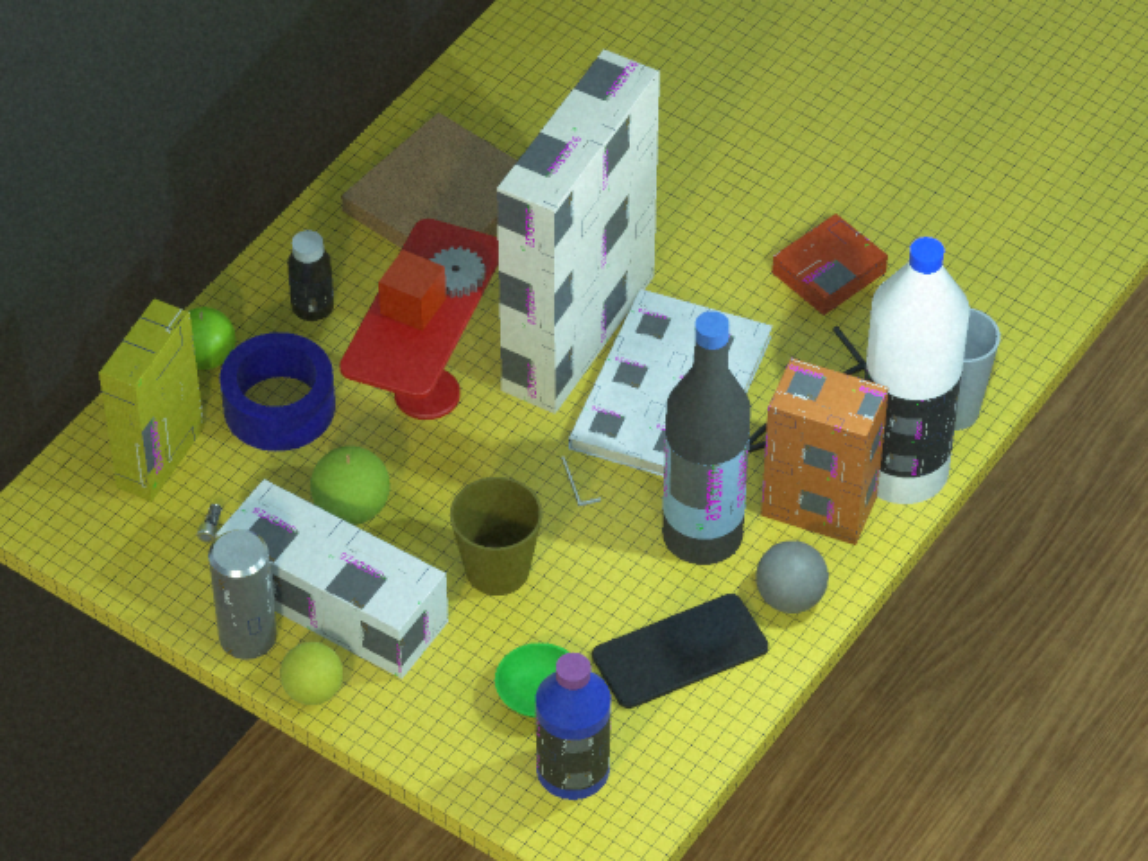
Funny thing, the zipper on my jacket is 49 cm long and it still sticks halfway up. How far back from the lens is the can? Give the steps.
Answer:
Real span: about 5.1 cm
Endpoints: (214, 597), (271, 591)
Span in the image = sqrt((271 - 214)^2 + (597 - 591)^2) = 57 px
Focal length: about 3720 px
Distance from the camera = focal length * real span / span in the image = 3720 * 5.1 / 57 = 332.8 cm
